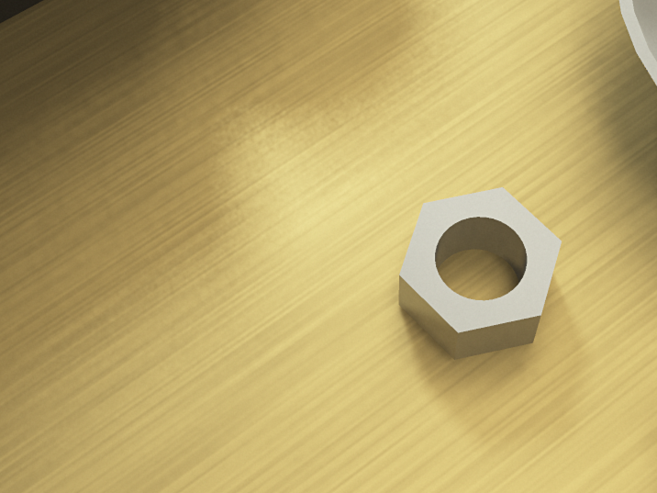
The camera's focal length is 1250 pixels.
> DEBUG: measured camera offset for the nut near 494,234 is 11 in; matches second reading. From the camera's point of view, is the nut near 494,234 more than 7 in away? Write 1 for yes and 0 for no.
1
